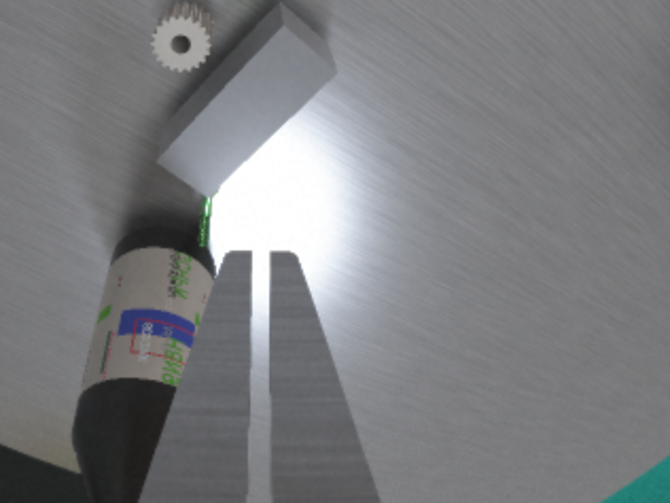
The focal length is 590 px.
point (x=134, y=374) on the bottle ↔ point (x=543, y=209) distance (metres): 0.203
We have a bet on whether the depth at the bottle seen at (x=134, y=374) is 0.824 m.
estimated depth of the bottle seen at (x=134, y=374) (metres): 0.197
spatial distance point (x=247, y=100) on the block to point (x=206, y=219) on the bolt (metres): 0.073
